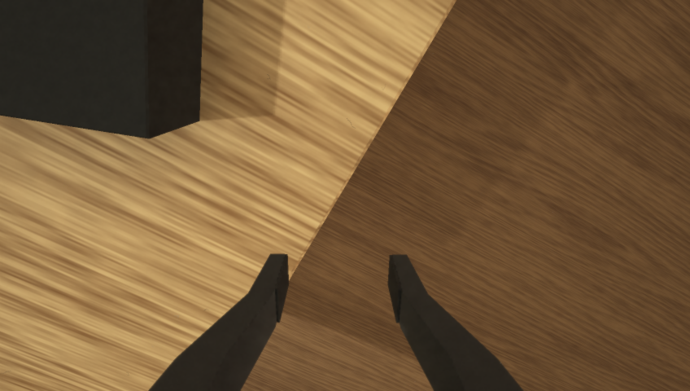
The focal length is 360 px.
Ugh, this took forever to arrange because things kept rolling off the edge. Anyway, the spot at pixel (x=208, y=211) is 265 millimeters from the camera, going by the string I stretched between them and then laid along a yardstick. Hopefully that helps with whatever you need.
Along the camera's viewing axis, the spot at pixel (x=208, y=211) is 265 millimeters out.
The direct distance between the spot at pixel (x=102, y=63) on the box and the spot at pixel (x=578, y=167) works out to 1426 millimeters.
